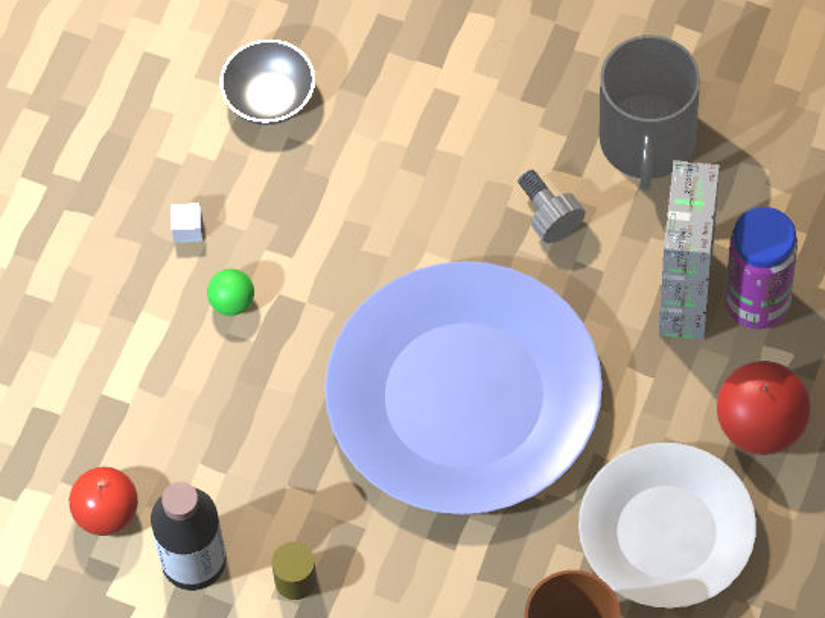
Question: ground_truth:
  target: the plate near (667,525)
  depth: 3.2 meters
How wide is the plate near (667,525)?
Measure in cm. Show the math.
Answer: Depth ≈ 320.0 cm (as stated)
Edge pixels: (579, 525), (755, 525)
Size in pixels = 755 - 579 = 176 px
Focal length ≈ 3640 px
Actual size = depth · size in pixels / focal length = 320.0 · 176 / 3640 = 15.5 cm
